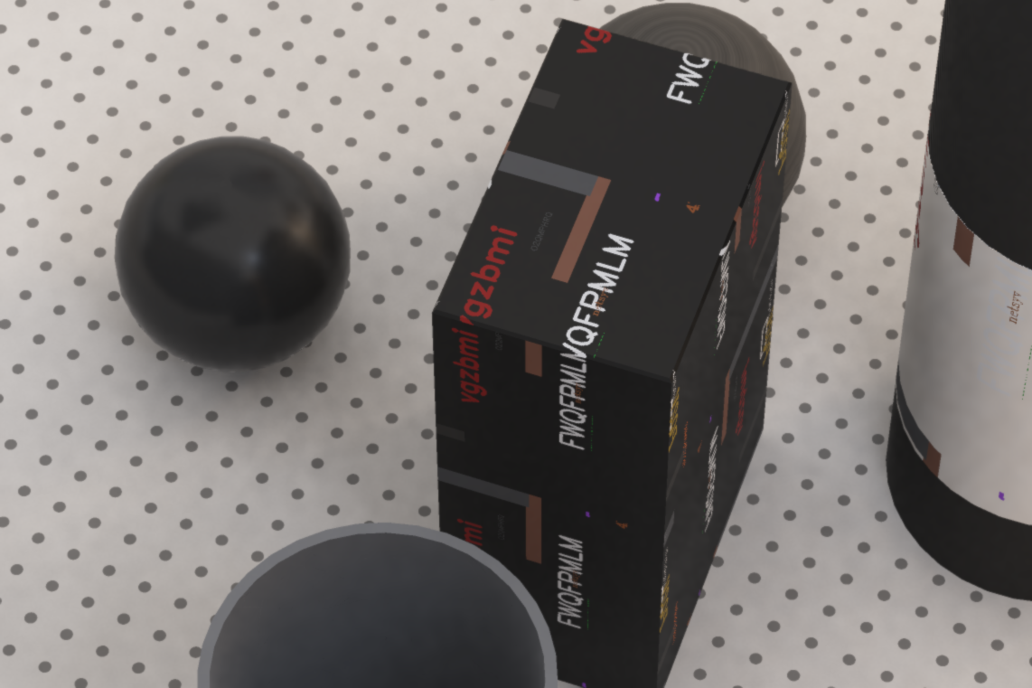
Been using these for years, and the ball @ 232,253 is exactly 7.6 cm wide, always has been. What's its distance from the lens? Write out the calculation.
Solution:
Actual size = 7.6 cm (from the question)
Edges: (115, 254), (350, 254)
Size in pixels = 350 - 115 = 235 px
Focal length ≈ 4220 px
Distance = focal length * actual size / size in pixels = 4220 * 7.6 / 235 = 136.5 cm
